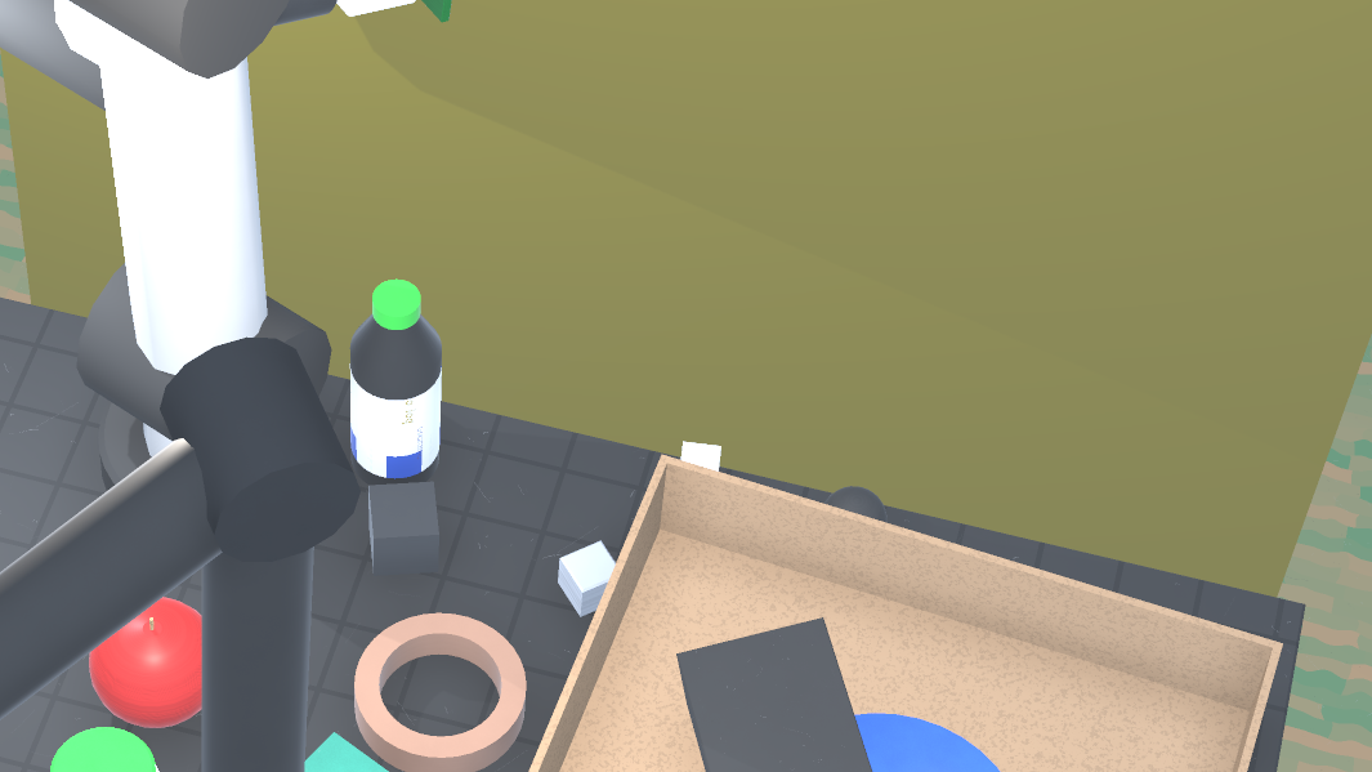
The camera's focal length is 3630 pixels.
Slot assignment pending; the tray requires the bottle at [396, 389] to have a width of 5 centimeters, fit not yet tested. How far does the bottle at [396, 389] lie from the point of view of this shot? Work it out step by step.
Actual size ~ 5.7 cm
Edges: (351, 382), (441, 382)
Size in the image = 441 - 351 = 90 px
Depth = focal length * actual size / size in the image = 3630 * 5.7 / 90 = 229.9 cm
